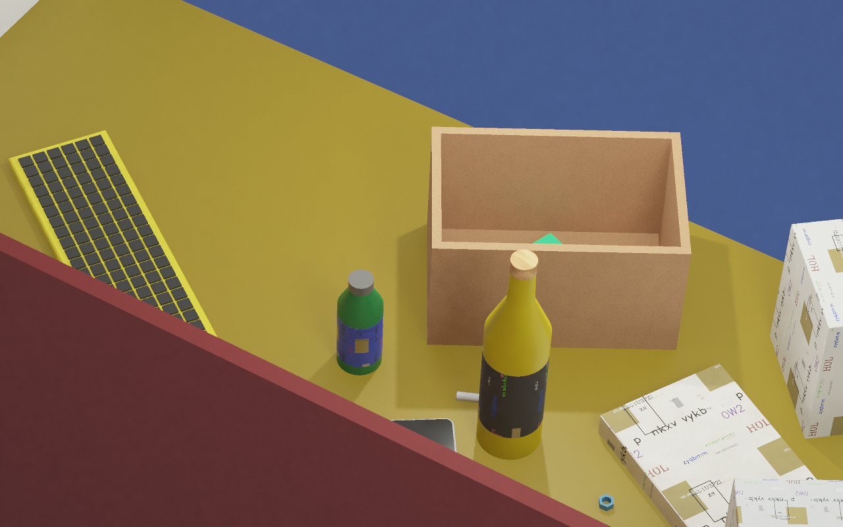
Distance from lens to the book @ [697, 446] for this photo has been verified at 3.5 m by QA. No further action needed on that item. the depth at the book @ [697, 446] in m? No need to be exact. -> The camera is separated from the book @ [697, 446] by 3.5 m.
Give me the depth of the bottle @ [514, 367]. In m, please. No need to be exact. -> The range from the camera to the bottle @ [514, 367] is 3.4 m.
